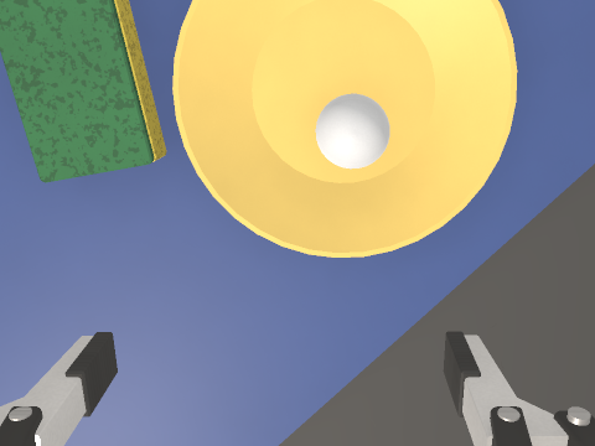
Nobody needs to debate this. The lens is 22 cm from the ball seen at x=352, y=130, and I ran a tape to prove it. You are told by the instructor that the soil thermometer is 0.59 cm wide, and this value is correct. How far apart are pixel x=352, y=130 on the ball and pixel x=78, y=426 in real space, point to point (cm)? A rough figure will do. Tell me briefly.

Straight line: 21 cm.

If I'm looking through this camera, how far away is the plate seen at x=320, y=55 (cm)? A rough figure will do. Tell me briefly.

24 cm from the camera.

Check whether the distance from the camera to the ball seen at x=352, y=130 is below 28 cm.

Yes

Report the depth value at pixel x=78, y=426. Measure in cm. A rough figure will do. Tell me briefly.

30 cm from the camera.

